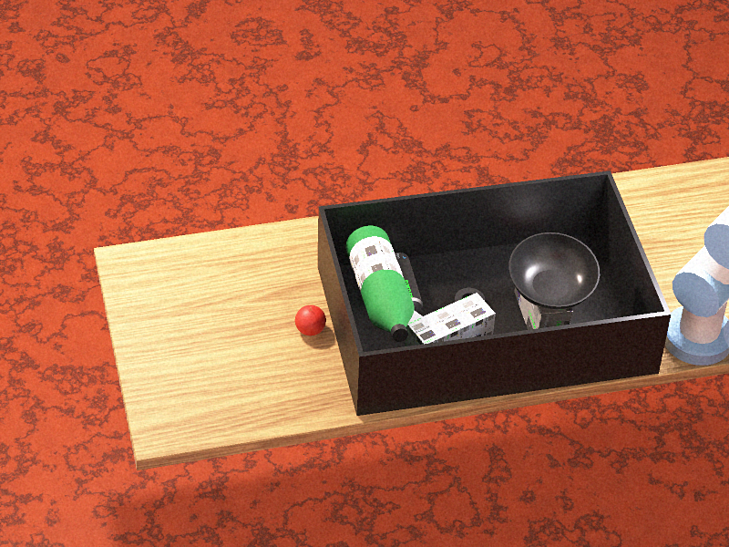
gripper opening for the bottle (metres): 0.09
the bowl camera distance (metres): 3.88
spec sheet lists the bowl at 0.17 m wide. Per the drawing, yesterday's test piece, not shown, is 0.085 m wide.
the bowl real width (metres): 0.17
